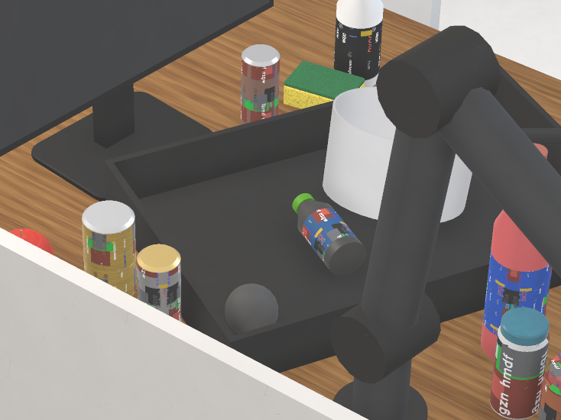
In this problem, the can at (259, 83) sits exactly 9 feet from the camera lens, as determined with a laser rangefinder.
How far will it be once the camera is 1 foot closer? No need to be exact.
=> 8 feet
